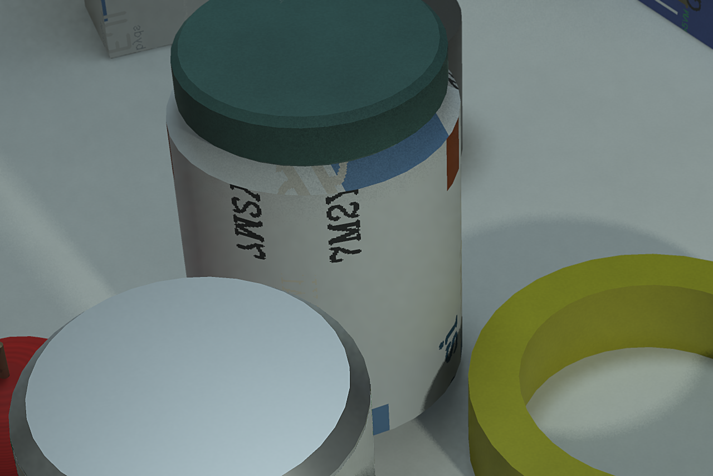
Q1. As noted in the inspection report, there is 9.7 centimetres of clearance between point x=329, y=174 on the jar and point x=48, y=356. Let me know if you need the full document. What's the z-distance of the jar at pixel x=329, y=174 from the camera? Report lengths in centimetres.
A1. Roughly 45.3 centimetres.

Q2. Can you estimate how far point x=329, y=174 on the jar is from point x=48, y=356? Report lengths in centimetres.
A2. 9.7 centimetres.

